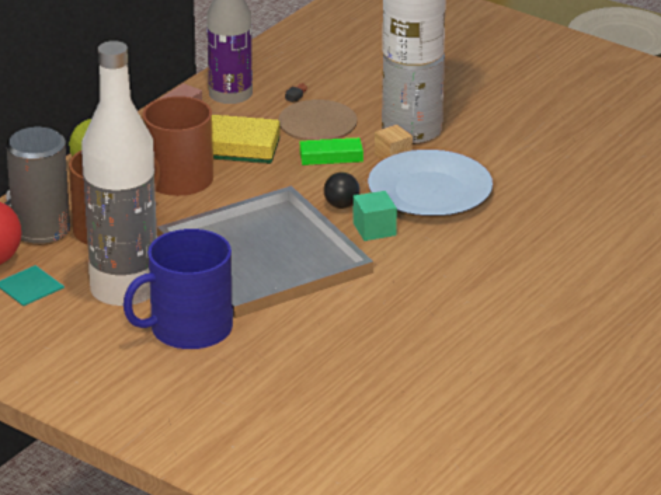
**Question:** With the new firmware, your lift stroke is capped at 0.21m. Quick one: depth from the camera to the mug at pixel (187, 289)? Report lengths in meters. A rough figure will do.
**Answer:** 2.6m.

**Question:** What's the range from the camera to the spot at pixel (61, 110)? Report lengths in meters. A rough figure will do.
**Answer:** 3.5m.

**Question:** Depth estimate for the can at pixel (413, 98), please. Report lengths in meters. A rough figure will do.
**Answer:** 2.9m.

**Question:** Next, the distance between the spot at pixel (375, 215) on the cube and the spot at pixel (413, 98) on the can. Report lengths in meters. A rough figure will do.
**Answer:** 0.2m.

